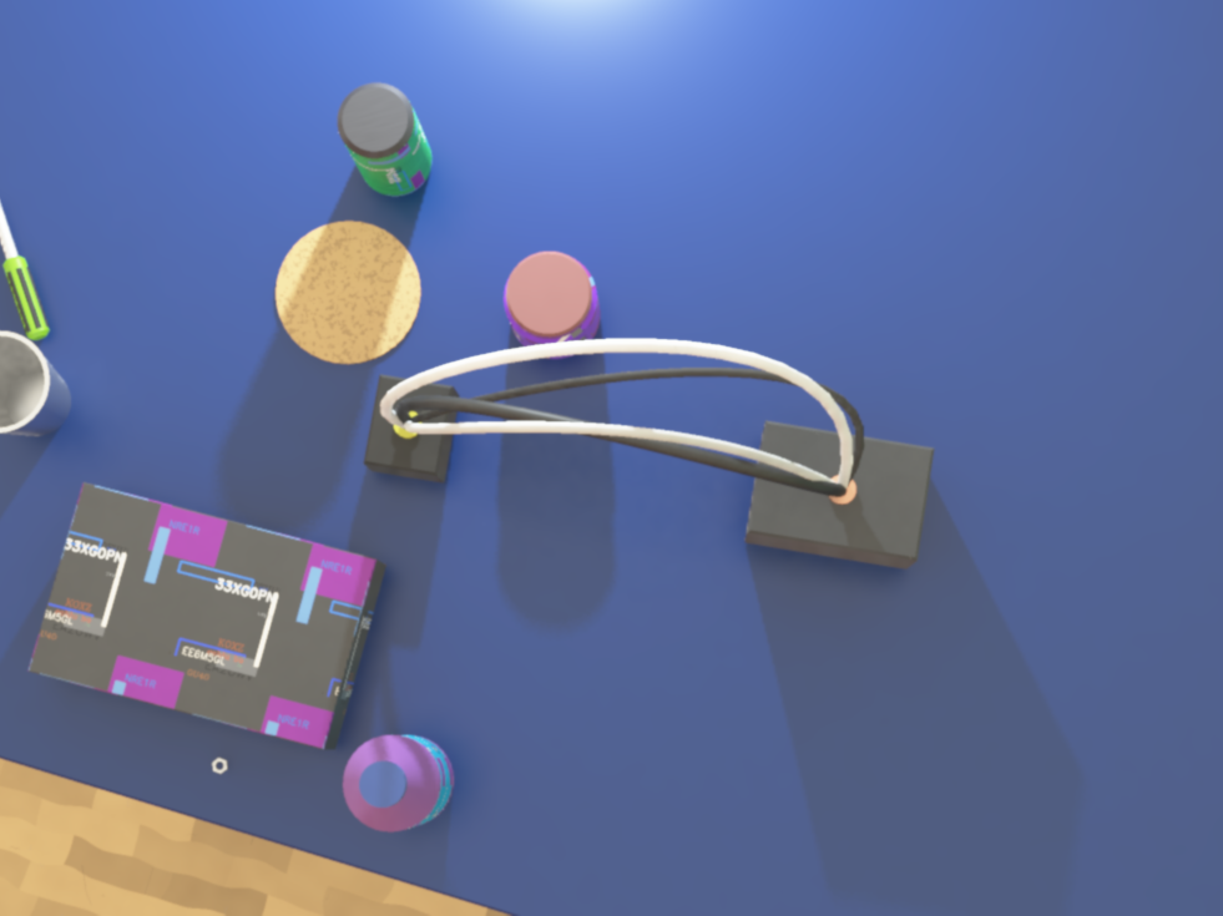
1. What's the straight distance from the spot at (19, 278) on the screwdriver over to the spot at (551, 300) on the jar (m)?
0.4 m or so.
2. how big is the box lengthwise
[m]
0.22 m end to end.
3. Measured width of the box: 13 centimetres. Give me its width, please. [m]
It's 0.13 m.
